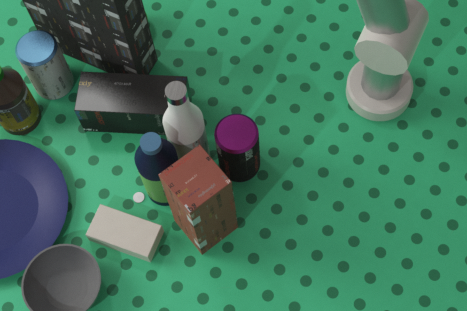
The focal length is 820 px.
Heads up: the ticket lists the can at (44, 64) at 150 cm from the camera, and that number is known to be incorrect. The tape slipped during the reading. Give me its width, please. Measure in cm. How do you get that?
Distance from the camera: about 130.1 cm
Edges: (26, 74), (63, 55)
Span in pixels = sqrt((63 - 26)^2 + (74 - 55)^2) = 42 px
True span = distance from the camera * span in pixels / focal length = 130.1 * 42 / 820 = 6.7 cm
